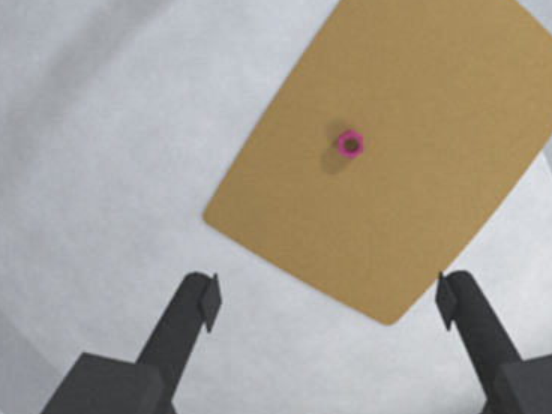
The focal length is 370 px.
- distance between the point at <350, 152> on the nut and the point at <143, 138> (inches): 9
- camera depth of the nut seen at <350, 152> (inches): 15
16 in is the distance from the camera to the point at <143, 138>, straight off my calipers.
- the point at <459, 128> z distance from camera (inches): 14
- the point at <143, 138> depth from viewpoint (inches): 16
